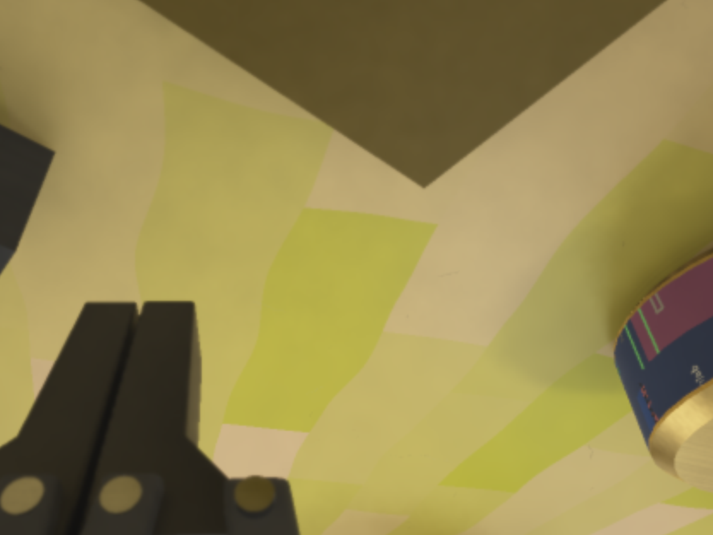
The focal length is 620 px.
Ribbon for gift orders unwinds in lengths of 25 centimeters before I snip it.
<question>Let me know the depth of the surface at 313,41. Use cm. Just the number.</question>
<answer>10</answer>
